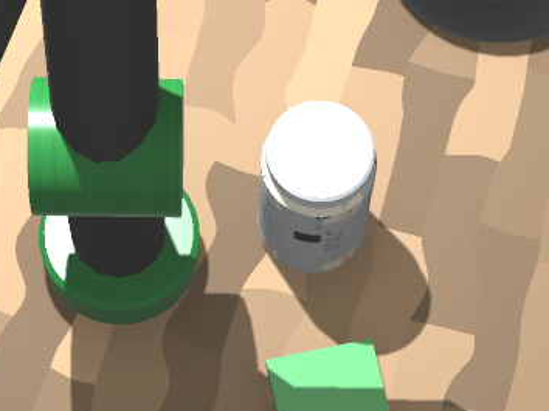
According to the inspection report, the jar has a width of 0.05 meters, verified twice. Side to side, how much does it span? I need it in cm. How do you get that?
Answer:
True size ~ 5.0 cm (given)
There's nothing to calculate: the width is 5.0 cm.
